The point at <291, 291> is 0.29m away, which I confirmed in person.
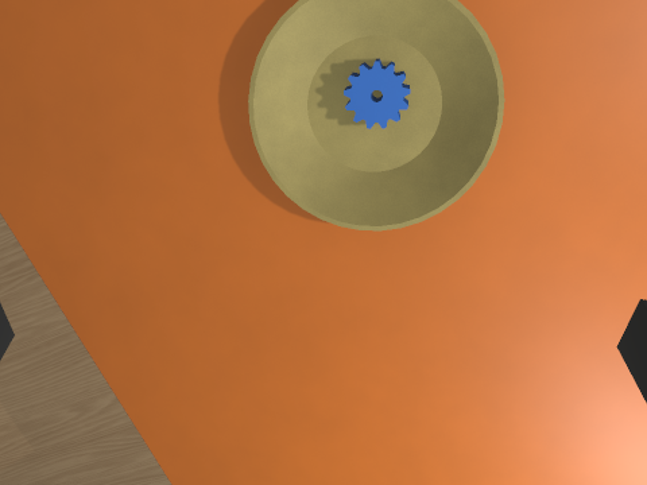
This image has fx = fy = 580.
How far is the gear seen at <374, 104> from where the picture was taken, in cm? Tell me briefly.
The camera is 23.5 cm from the gear seen at <374, 104>.
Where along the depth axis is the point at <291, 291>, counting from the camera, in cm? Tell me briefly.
No need to estimate: it's 29 cm.
